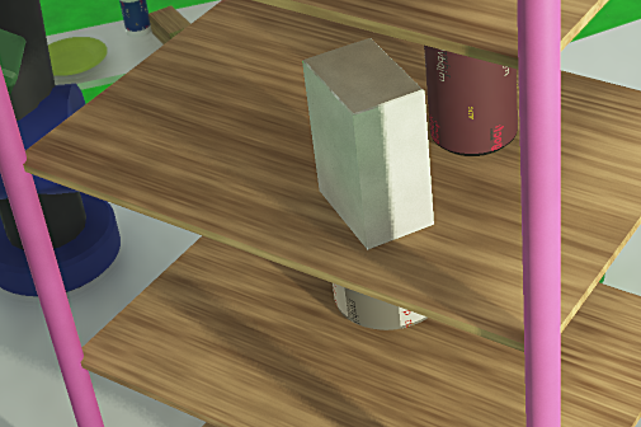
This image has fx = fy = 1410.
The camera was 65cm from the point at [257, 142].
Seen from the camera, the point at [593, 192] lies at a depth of 59.5cm.
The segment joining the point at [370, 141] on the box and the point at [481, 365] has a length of 19.2cm.
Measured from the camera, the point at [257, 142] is 65cm away.
